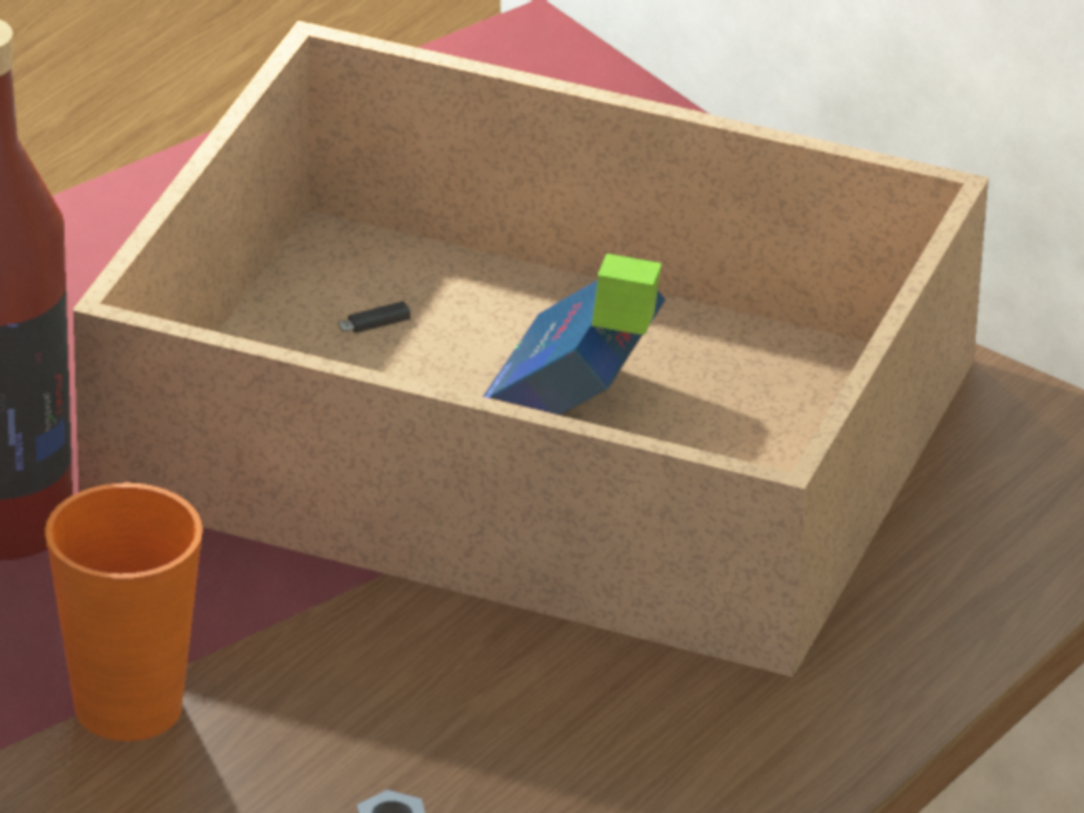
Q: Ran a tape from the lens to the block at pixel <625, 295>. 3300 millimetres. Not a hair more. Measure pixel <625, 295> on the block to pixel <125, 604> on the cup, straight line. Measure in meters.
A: 0.38
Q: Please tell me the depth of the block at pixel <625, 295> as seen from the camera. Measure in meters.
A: 3.3
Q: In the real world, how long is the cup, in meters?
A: 0.13
